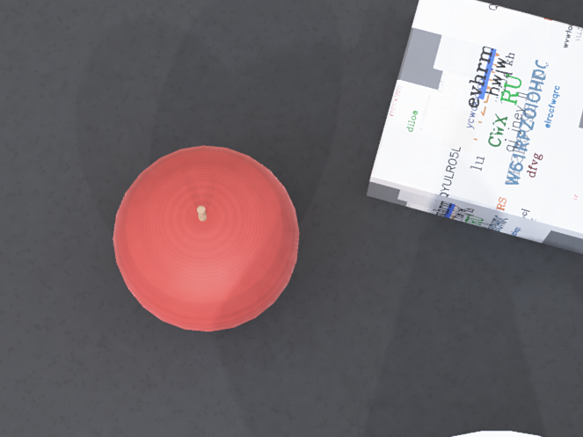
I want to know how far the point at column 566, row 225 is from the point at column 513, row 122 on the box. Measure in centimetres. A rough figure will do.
Roughly 4 centimetres.
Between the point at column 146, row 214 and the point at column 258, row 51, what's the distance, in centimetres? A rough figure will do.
Roughly 10 centimetres.
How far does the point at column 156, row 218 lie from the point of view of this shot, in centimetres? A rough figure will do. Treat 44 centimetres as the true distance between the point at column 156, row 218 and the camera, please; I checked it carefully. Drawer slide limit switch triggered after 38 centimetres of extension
44 centimetres.
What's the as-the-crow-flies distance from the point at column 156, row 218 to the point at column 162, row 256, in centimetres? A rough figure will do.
Roughly 1 centimetre.
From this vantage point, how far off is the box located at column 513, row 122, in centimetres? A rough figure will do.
Roughly 47 centimetres.
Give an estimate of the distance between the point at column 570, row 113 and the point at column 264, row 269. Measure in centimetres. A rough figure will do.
Roughly 11 centimetres.
